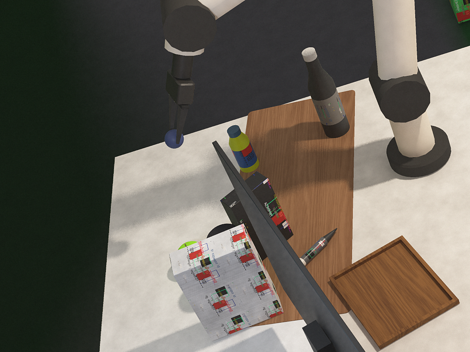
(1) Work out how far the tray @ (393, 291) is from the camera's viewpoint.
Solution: Estimated at 1.85m.
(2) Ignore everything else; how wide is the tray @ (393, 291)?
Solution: It measures about 0.17m.
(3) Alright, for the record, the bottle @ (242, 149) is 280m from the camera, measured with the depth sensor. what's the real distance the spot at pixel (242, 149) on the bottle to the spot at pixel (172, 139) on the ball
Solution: Approximately 0.28m.
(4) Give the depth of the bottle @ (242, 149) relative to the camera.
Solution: Roughly 2.22m. The 280m figure must have the wrong number or unit.
